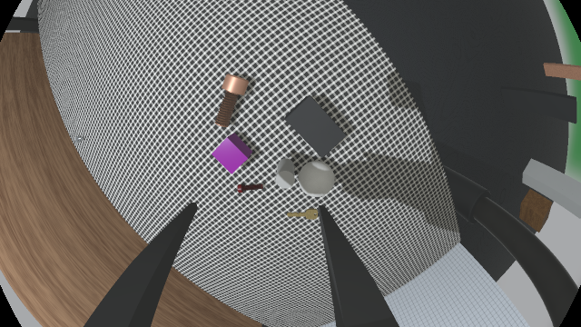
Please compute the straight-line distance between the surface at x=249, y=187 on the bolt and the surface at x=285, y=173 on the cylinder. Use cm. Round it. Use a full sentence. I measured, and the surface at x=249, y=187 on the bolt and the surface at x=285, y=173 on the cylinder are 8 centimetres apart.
The Euclidean distance from the surface at x=249, y=187 on the bolt to the surface at x=285, y=173 on the cylinder measures 8 centimetres.
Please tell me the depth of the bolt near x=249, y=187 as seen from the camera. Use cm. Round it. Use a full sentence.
Along the camera's viewing axis, the bolt near x=249, y=187 is 29 centimetres out.
